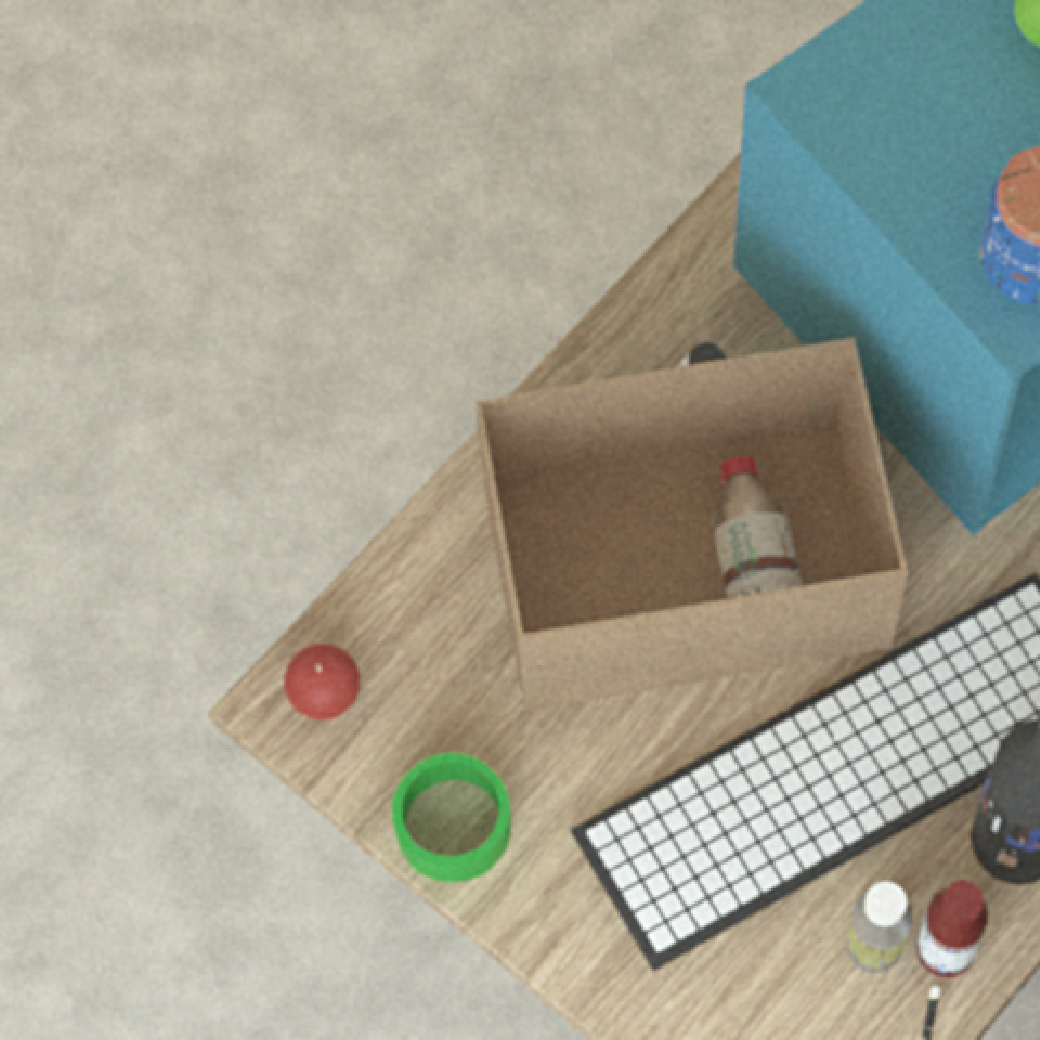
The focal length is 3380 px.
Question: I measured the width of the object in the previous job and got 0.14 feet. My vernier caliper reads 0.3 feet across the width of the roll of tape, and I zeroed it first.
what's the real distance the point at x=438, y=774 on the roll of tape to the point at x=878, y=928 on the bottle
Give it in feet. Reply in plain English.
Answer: Straight line: 1.2 feet.

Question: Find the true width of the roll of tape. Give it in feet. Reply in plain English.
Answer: That's given as 0.3 feet.

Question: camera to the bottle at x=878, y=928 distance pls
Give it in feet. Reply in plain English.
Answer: It's 8.4 feet away.

